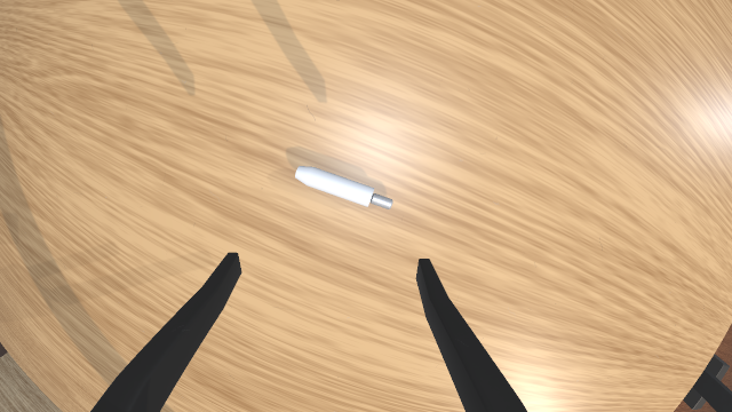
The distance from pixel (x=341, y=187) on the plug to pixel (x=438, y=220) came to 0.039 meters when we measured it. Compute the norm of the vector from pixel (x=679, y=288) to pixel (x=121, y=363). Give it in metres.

0.361

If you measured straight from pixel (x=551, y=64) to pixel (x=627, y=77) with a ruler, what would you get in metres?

0.044

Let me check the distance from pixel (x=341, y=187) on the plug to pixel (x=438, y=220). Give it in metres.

0.039

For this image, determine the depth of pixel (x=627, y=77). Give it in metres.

0.1

